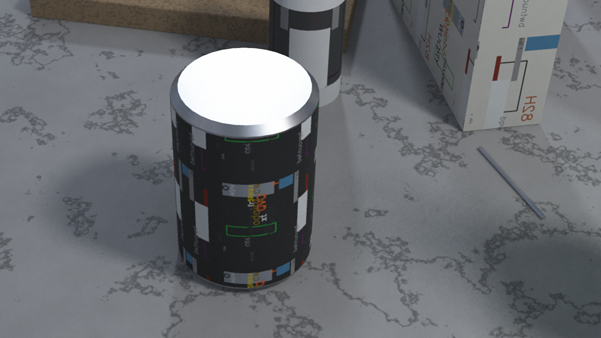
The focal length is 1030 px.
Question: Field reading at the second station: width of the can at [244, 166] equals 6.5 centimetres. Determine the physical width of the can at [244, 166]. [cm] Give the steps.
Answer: Real span ≈ 6.5 cm (as stated)
Answer: 6.5 cm
